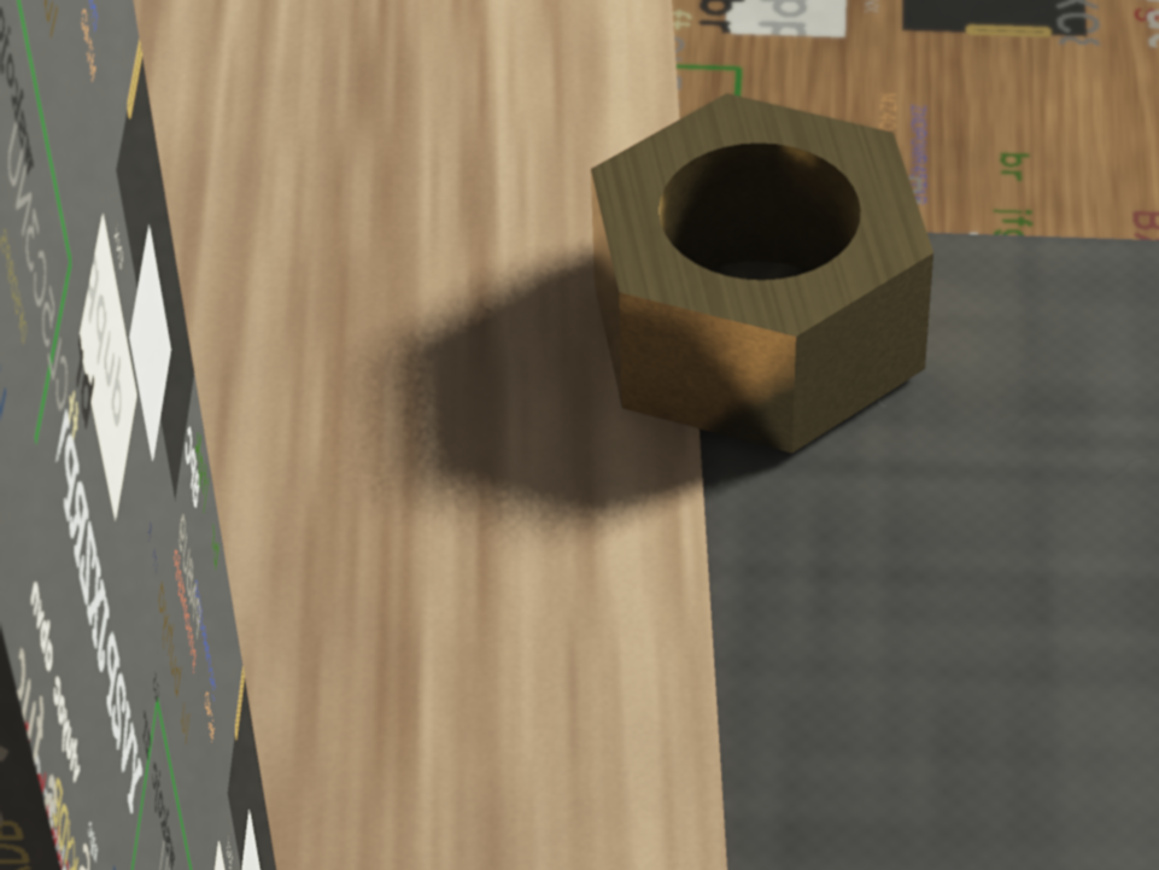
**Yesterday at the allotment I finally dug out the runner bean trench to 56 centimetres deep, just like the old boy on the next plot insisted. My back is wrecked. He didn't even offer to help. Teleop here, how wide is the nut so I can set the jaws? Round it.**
Looks like 4 centimetres.

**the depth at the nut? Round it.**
Approximately 40 centimetres.

